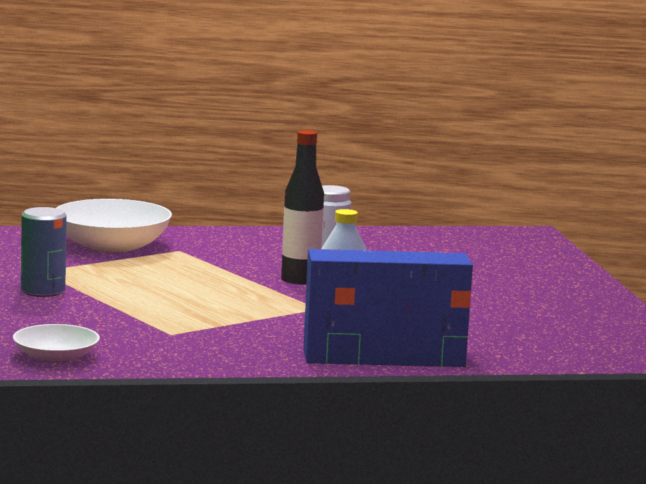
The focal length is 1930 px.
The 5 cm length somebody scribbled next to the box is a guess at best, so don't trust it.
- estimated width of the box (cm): 15
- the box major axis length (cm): 22
